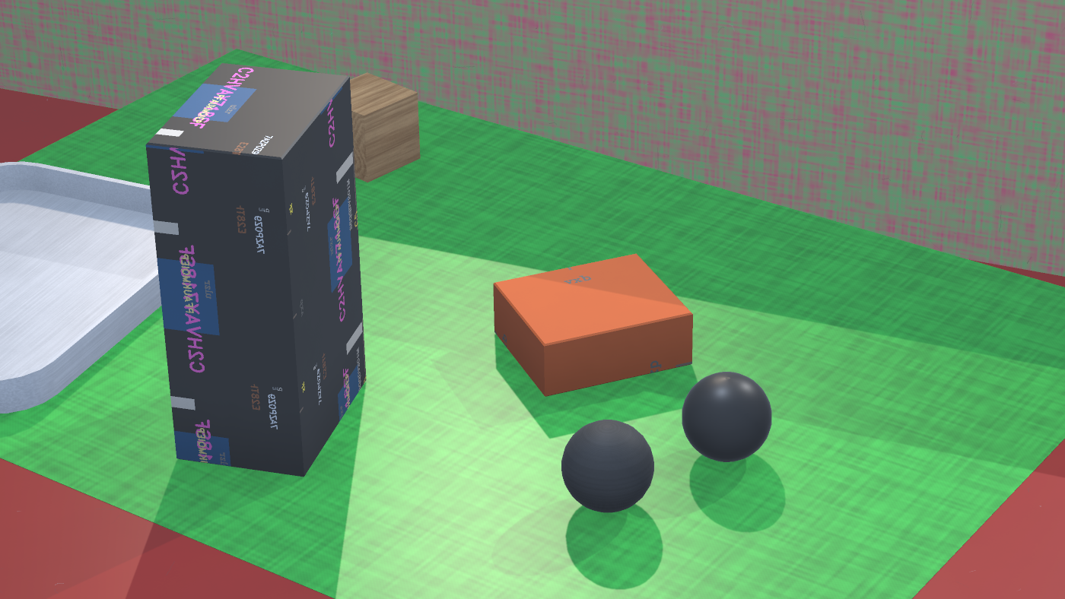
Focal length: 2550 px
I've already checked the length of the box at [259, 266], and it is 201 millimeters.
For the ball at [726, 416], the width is 44 millimeters.
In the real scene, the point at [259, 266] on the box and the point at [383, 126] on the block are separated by 345 millimeters, point to point.
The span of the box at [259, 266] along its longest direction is 201 millimeters.
